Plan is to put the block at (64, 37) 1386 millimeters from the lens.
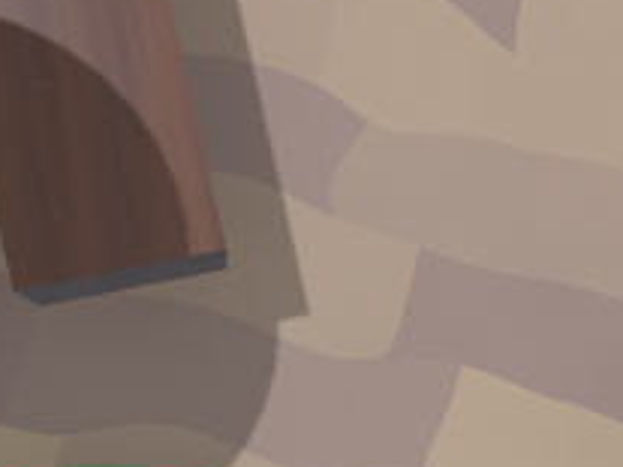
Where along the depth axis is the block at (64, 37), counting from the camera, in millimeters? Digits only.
189
